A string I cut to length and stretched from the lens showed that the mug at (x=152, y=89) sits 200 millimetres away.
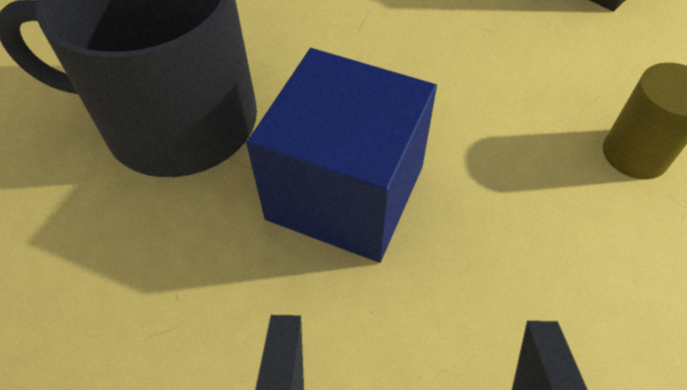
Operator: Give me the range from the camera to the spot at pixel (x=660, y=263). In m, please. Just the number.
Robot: 0.217
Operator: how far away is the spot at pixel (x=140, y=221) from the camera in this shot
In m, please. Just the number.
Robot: 0.23
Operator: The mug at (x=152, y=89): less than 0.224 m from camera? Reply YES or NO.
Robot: YES.
